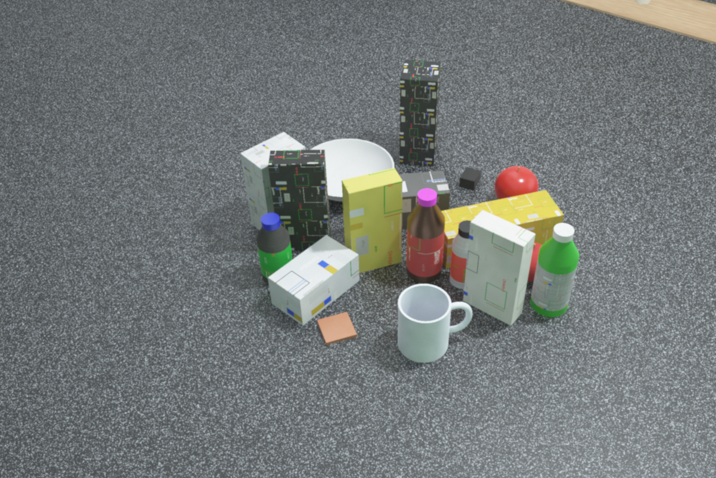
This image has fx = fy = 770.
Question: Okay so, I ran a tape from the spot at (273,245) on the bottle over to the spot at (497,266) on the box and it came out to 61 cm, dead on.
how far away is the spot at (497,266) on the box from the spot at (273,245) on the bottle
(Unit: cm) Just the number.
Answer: 61

